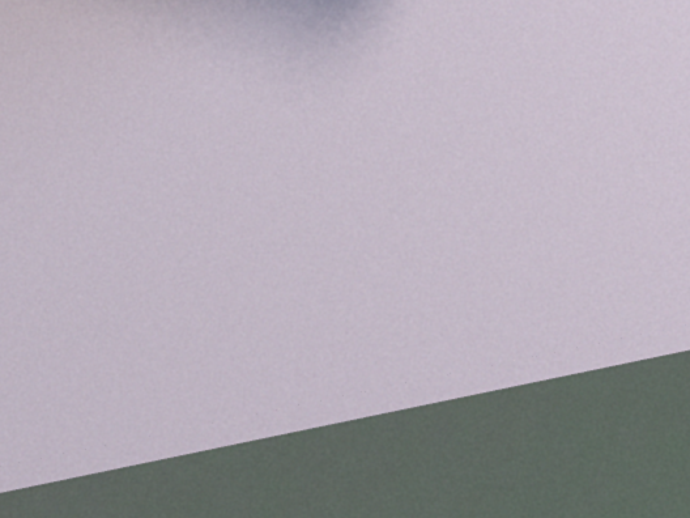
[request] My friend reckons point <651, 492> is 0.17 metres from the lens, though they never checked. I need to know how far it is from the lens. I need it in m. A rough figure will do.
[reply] ~0.5 metres.
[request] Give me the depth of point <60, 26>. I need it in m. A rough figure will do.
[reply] ~0.48 metres.
